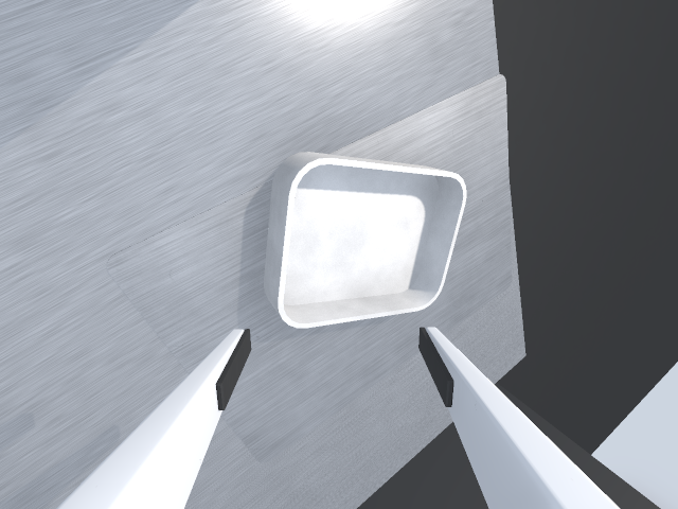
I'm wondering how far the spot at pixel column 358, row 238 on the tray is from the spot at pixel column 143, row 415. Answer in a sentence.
They're about 0.204 meters apart.
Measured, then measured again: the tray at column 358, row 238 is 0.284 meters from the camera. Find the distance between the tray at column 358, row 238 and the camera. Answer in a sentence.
It's 0.284 meters, as stated.
